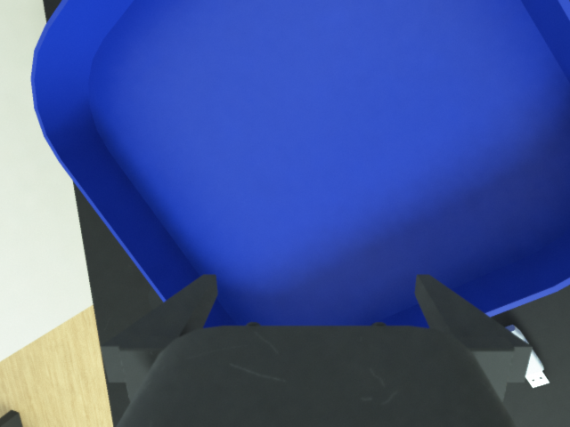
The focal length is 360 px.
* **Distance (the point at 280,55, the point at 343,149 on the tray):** 7.6 cm.
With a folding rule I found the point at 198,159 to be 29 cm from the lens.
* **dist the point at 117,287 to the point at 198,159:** 17.2 cm.
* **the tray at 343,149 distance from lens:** 24.4 cm.
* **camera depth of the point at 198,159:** 29 cm.
